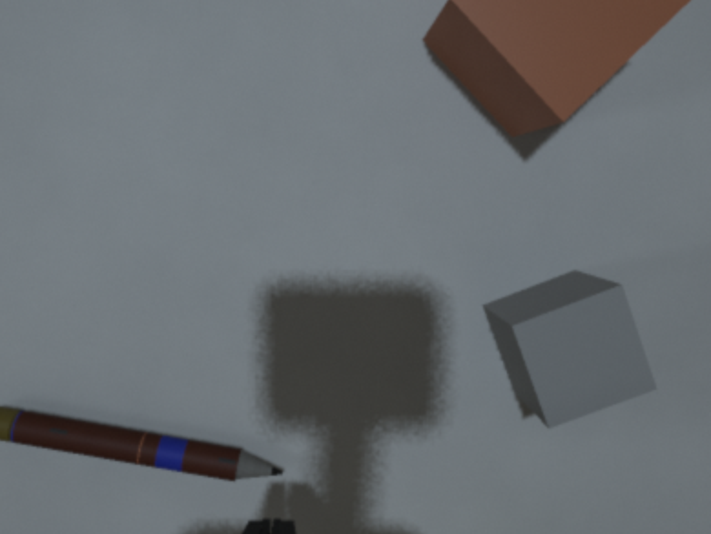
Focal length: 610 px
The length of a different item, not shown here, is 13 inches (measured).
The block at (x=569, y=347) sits 6 inches from the camera.
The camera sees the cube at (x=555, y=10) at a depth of 6 inches.
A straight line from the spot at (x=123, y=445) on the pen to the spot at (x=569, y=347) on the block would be 5 inches long.
